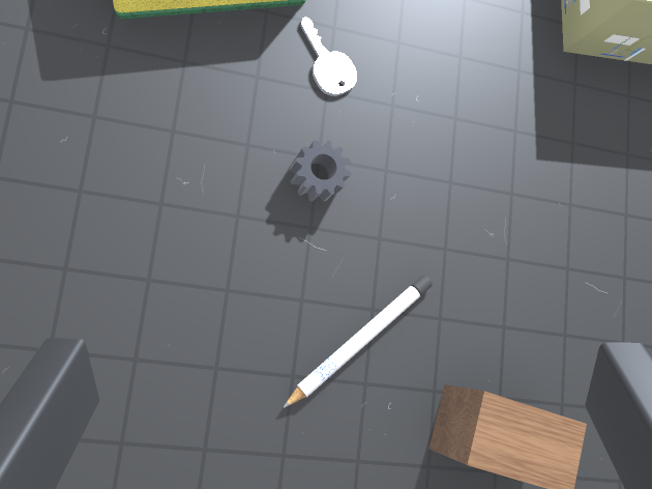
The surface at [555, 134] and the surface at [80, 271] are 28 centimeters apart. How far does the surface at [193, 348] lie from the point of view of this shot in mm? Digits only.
305
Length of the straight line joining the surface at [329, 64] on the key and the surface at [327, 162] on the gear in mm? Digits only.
58
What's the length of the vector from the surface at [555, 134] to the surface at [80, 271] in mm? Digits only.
280
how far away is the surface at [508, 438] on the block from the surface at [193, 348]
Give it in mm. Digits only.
157
